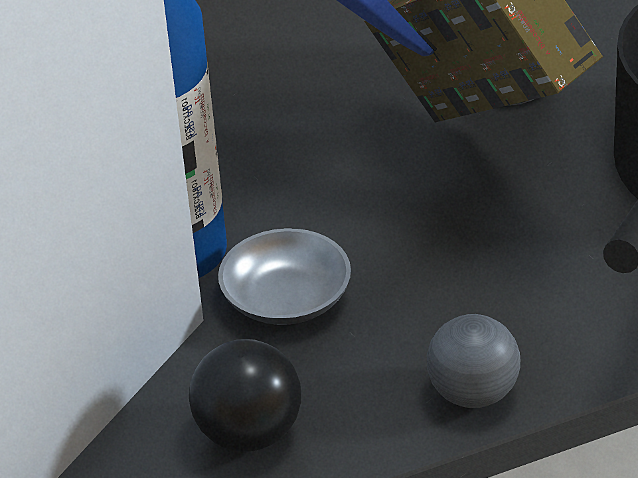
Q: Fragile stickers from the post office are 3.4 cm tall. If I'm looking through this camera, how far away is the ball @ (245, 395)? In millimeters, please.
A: 1102
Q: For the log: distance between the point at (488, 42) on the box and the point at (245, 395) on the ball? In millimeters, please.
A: 266
